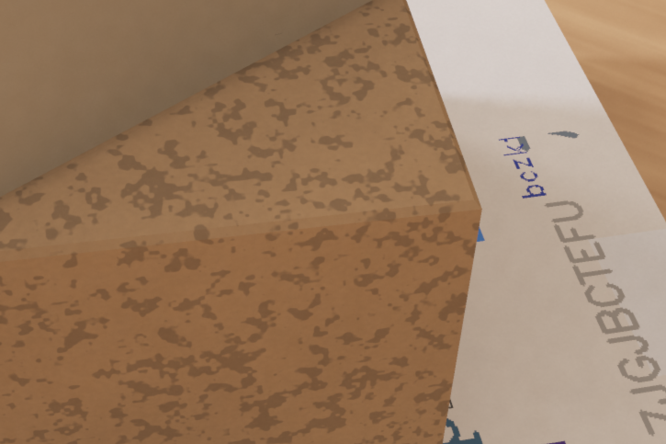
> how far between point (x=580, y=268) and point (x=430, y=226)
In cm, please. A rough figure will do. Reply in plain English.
Close to 9 centimeters.
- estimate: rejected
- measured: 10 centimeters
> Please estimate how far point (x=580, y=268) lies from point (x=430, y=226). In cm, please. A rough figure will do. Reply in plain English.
The answer is 10 centimeters.
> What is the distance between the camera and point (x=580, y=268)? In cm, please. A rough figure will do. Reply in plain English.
25 centimeters.
